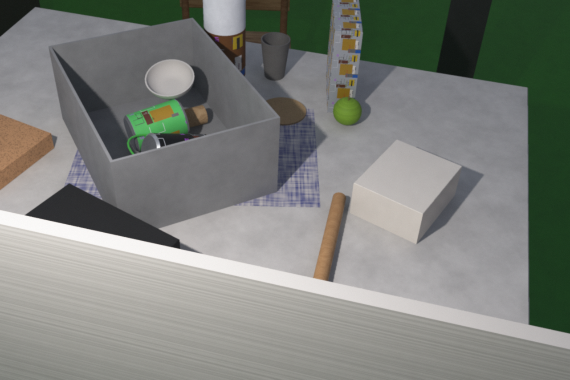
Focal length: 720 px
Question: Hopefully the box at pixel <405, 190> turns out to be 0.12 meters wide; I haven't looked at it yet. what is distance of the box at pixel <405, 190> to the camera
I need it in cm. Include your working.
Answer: Physical span ≈ 15.8 cm
Edges: (366, 171), (444, 207)
Span in pixels = √((444 − 366)² + (207 − 171)²) = 86 px
Distance = focal length × physical span ÷ span in pixels = 720 × 15.8 ÷ 86 = 132.3 cm
